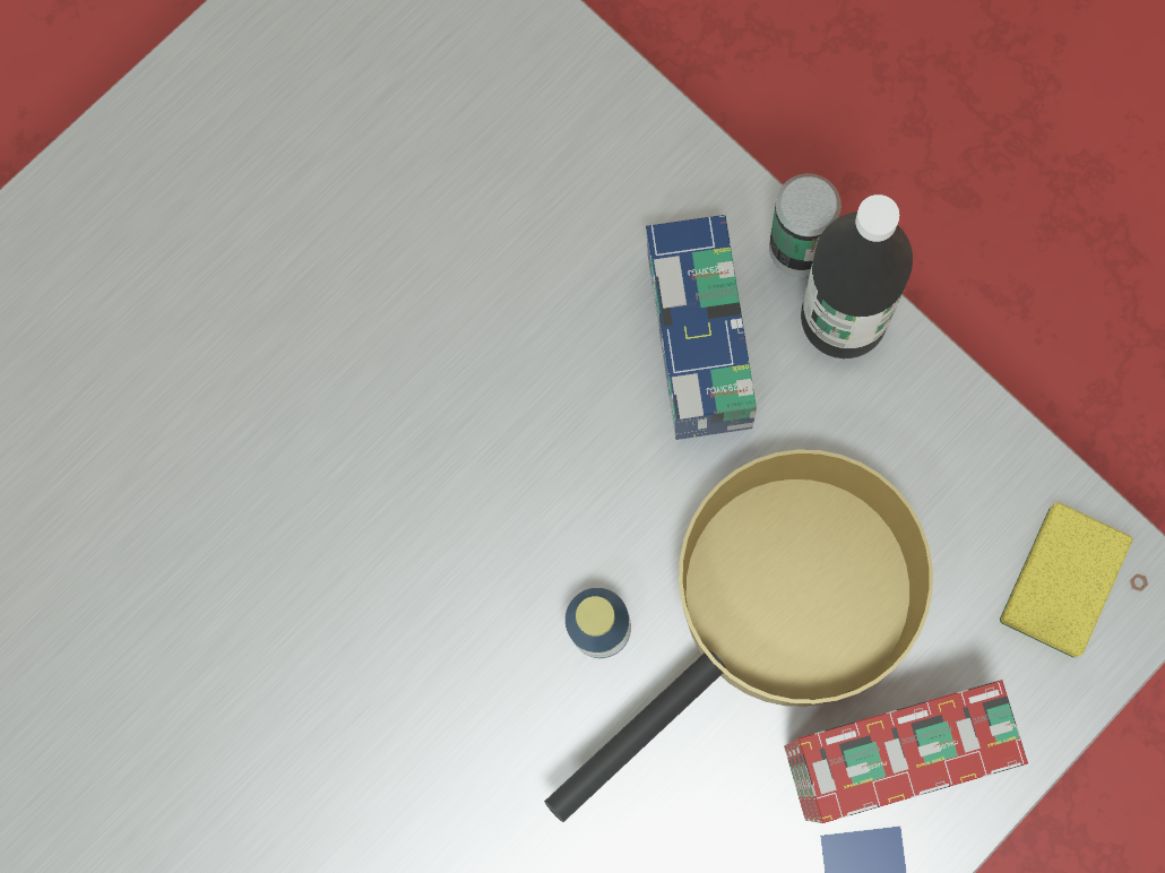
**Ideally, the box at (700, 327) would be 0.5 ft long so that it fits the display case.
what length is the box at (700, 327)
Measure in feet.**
roughly 0.6 ft

